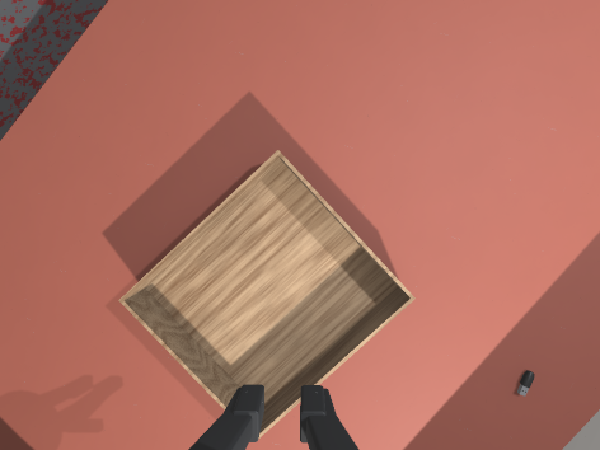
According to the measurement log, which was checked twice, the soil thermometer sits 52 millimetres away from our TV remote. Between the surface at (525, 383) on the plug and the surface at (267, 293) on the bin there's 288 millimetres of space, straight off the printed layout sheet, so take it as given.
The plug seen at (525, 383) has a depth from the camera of 395 millimetres.
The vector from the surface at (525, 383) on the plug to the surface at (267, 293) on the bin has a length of 288 millimetres.
